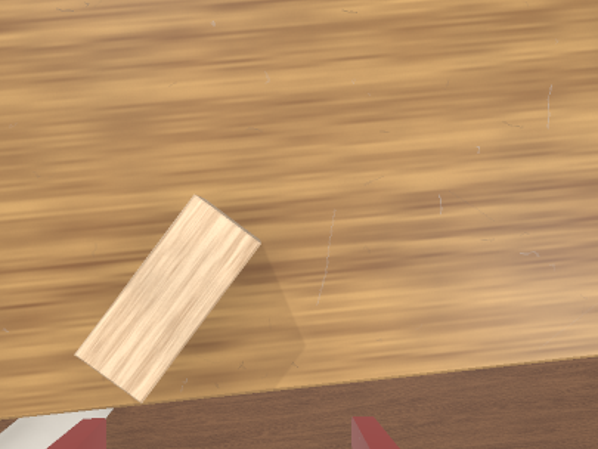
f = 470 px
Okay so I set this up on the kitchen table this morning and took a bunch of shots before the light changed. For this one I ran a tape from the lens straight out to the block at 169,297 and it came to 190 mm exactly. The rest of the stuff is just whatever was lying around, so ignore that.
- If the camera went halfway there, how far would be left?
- 95 mm
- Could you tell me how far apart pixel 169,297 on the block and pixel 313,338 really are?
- 83 mm
